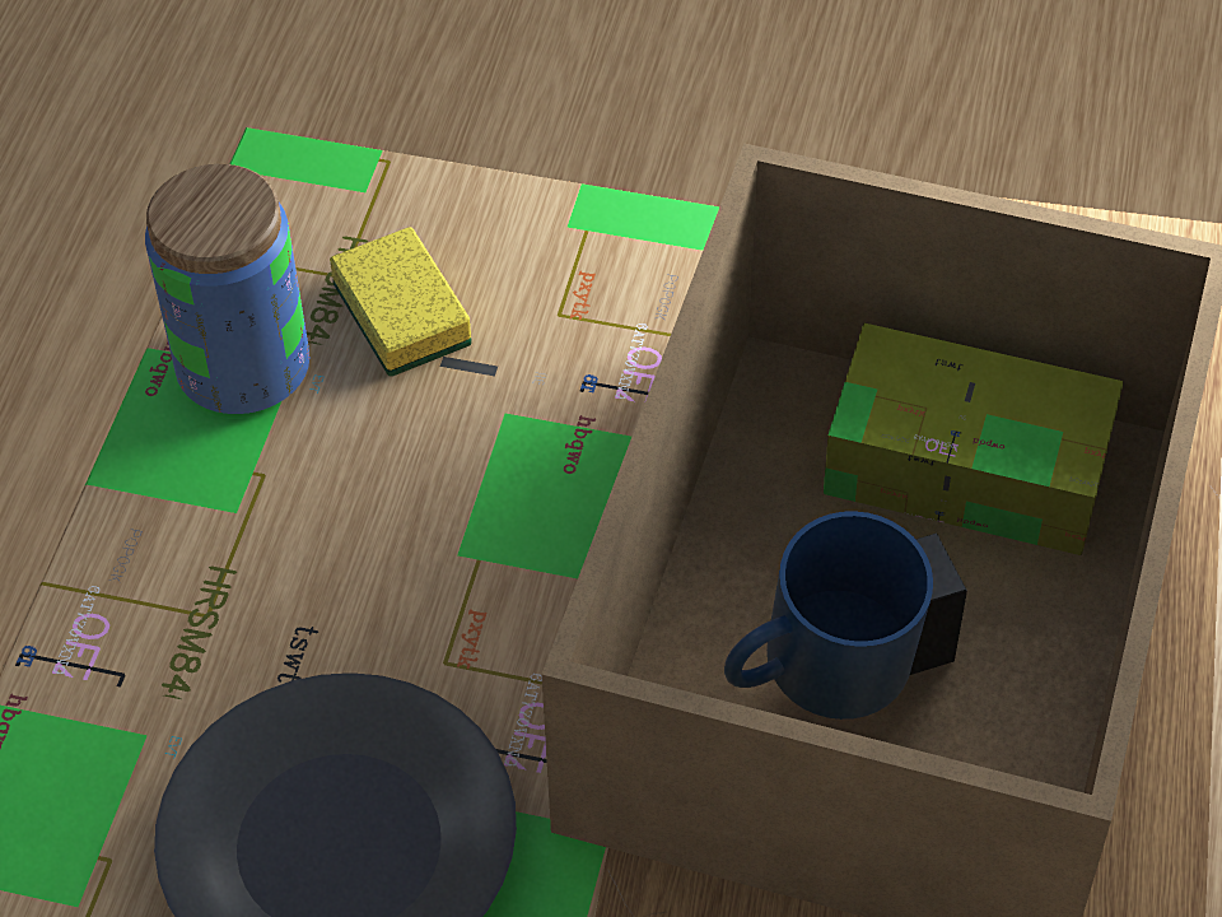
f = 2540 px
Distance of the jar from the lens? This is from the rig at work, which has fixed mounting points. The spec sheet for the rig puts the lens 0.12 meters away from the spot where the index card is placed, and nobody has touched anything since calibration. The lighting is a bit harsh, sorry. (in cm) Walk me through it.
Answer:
Actual size ≈ 16.6 cm
Edge pixels: (200, 165), (257, 410)
Apparent size = sqrt((257 - 200)^2 + (410 - 165)^2) = 252 px
Distance from the camera = focal length * actual size / apparent size = 2540 * 16.6 / 252 = 167.3 cm
